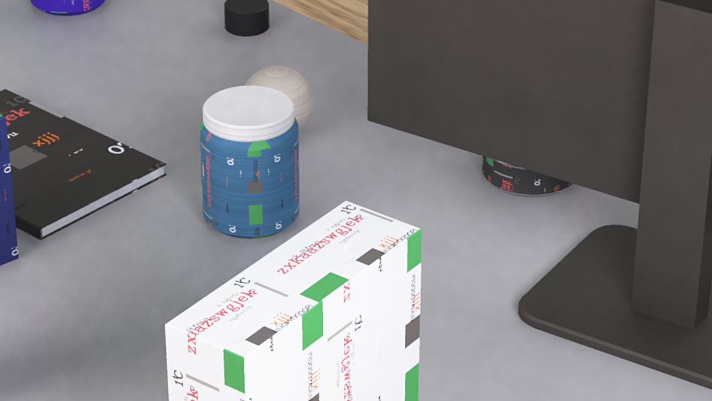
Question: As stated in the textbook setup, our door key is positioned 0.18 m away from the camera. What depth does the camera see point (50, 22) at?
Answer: 2.18 m

